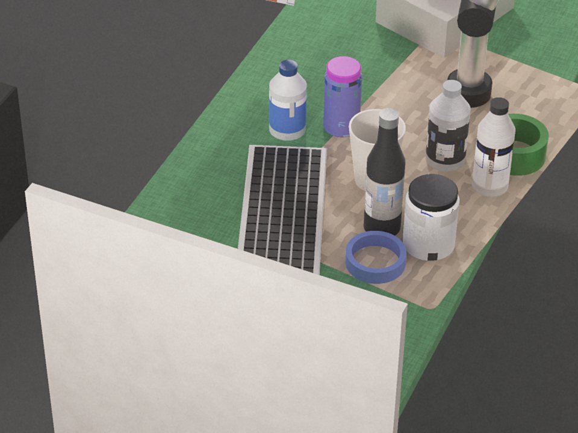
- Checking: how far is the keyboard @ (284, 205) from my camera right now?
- 2.81m
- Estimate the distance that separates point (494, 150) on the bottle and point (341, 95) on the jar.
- 0.28m
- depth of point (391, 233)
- 2.78m
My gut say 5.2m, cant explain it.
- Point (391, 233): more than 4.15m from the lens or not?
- no
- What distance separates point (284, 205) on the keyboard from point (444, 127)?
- 0.29m
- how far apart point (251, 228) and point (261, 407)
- 0.33m
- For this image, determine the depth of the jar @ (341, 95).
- 2.9m
